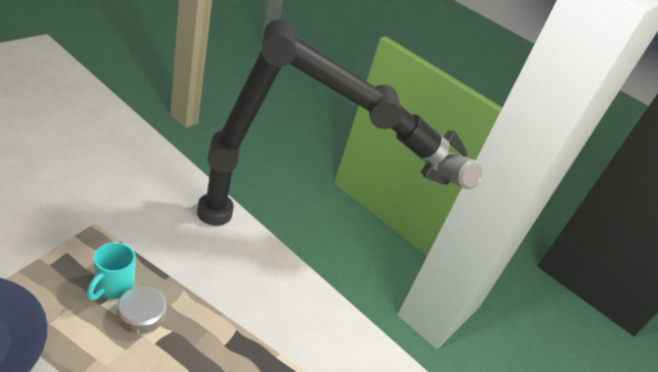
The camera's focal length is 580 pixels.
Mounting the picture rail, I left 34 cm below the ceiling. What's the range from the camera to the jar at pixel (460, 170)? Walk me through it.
Real span ~ 9.1 cm
Edges: (439, 162), (480, 178)
Span in pixels = sqrt((480 - 439)**2 + (178 - 162)**2) = 44 px
Depth = focal length * real span / span in pixels = 580 * 9.1 / 44 = 120.0 cm
